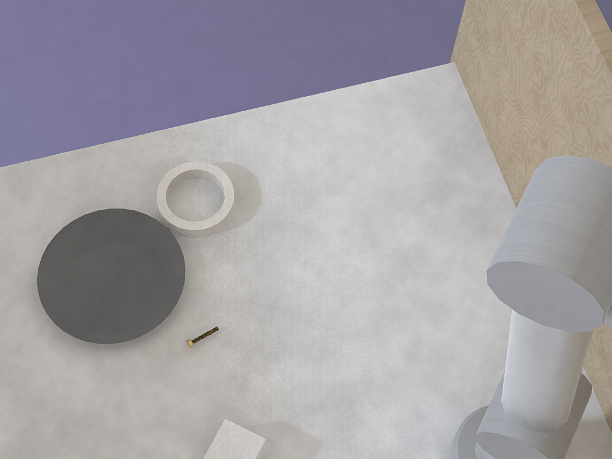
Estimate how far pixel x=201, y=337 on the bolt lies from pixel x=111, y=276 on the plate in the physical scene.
Roughly 14.2 centimetres in a straight line.
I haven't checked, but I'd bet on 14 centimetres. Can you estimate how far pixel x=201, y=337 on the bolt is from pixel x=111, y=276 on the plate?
They're about 14.2 centimetres apart.
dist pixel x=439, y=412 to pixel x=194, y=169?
Roughly 43.8 centimetres in a straight line.
